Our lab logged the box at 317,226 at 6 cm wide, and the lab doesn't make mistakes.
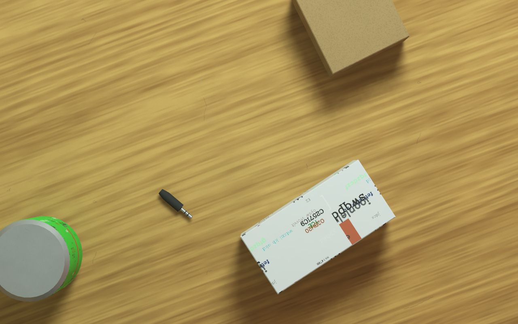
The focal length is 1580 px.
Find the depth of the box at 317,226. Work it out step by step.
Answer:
Real span = 6.0 cm (from the question)
Edges: (298, 196), (336, 255)
Span in pixels = sqrt((336 - 298)^2 + (255 - 196)^2) = 70 px
Depth = focal length * real span / span in pixels = 1580 * 6.0 / 70 = 135.4 cm
